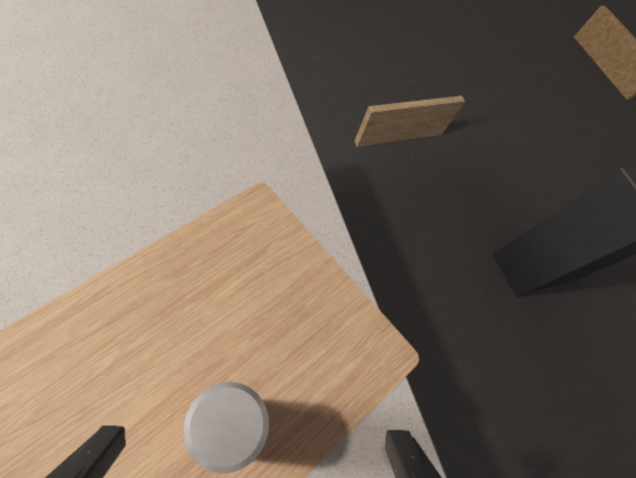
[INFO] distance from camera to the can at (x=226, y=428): 8.6 in.
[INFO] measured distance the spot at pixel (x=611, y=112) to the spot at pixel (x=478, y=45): 34.2 in.
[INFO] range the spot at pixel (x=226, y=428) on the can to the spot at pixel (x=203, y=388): 5.6 in.
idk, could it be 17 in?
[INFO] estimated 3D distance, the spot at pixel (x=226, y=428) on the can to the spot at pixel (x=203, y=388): 5.6 in.
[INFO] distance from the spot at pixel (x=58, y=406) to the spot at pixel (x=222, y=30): 22.2 in.
